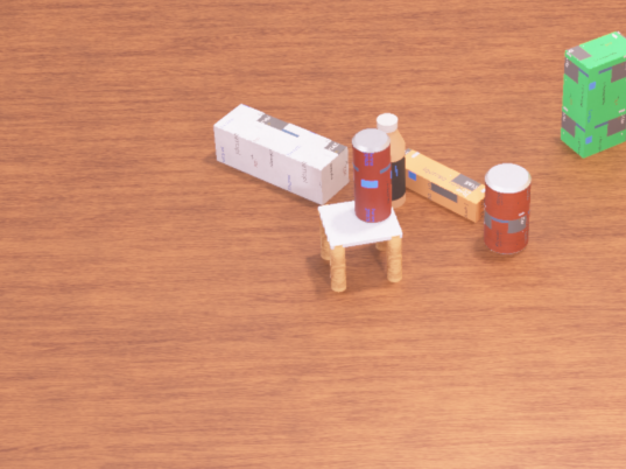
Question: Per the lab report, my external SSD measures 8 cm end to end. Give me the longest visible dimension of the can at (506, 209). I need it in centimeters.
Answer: 13 centimeters

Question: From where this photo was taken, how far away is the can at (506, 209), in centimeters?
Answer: 238 centimeters

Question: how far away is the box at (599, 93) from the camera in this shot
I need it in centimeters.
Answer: 256 centimeters

